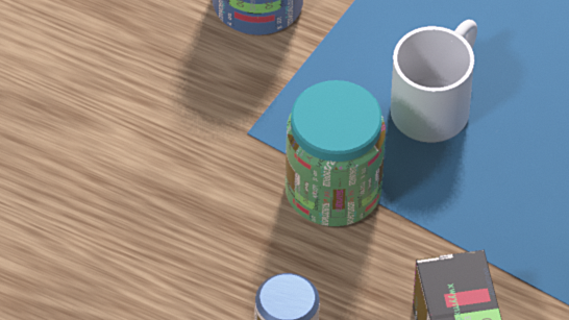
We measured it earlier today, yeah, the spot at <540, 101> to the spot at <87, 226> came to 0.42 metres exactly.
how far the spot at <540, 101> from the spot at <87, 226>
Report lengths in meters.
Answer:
0.42
